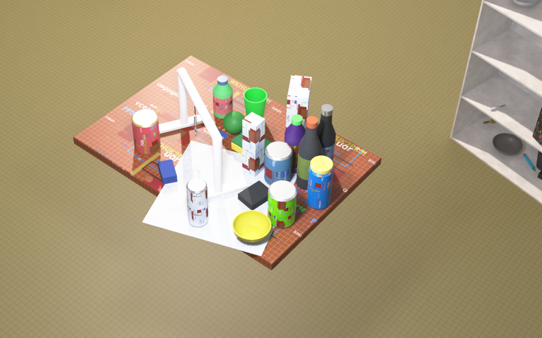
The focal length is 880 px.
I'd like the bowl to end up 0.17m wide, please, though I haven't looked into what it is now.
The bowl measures 0.1m across.
